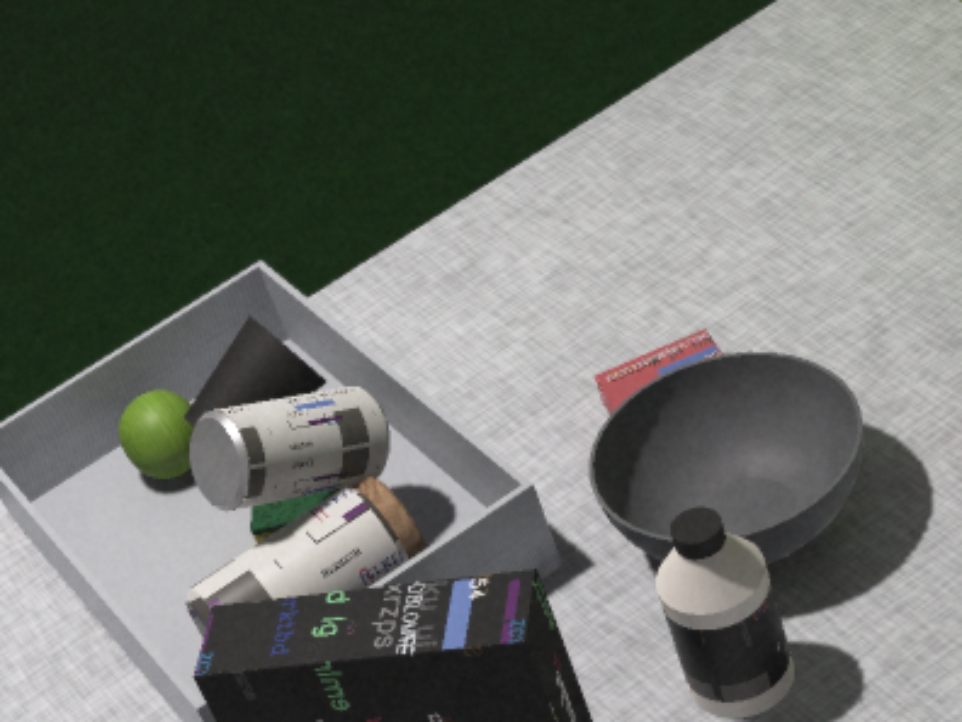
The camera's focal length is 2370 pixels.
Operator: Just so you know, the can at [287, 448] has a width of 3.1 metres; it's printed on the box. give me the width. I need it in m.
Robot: It looks closer to 0.06 metres, so I'd double-check that 3.1 metres.
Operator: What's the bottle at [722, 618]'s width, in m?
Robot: 0.06 metres
